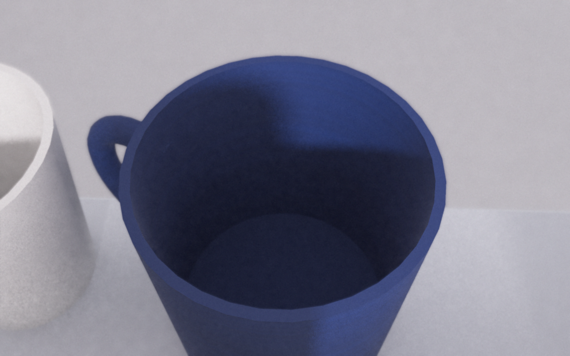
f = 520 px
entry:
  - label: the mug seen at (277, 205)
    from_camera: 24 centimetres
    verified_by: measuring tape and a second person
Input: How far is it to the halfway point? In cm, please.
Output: 12 centimetres.
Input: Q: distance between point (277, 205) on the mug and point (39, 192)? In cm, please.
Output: ~10.7 centimetres.
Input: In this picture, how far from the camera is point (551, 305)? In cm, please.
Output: ~22.4 centimetres.
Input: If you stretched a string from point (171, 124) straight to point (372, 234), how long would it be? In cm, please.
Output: ~9.7 centimetres.
